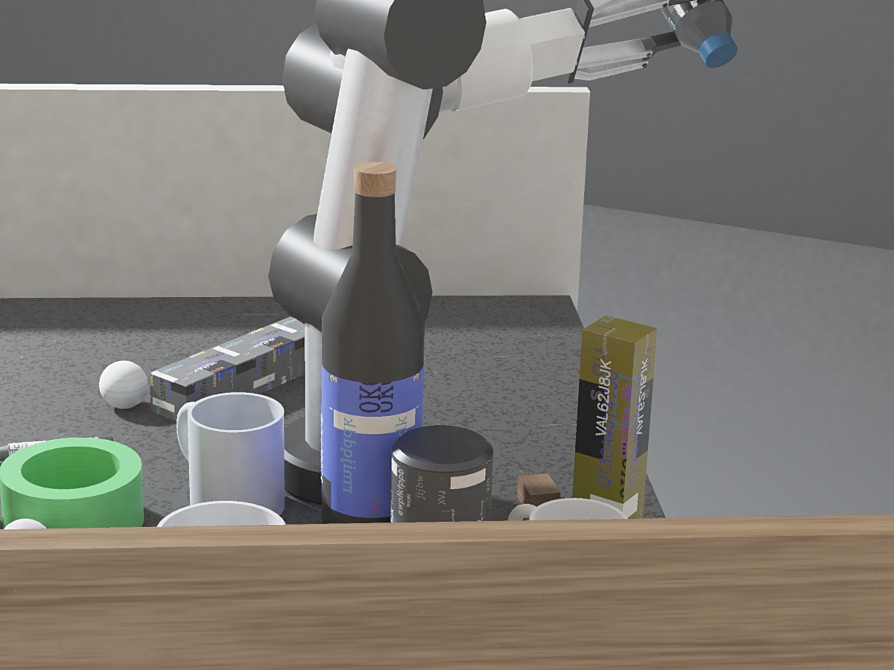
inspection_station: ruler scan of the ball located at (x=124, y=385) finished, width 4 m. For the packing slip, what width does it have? About 4 centimetres, going by the photo. Is 4 m a typo?
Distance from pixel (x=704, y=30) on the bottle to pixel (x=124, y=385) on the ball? 59 centimetres
